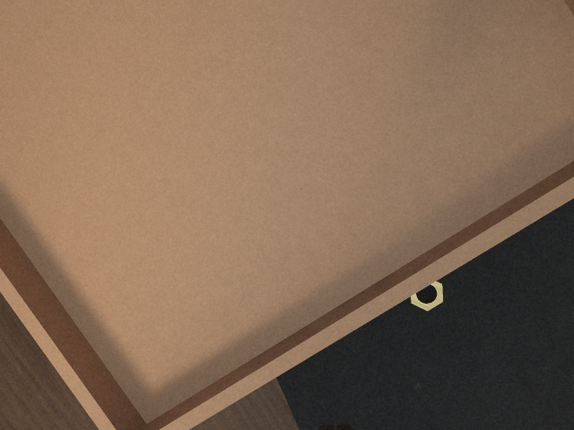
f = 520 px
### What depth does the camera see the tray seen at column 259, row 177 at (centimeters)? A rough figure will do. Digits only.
22

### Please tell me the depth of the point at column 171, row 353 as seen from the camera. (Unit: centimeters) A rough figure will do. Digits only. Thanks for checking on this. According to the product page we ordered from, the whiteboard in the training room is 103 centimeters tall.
24

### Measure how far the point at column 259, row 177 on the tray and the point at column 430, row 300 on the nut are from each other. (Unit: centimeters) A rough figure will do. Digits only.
9

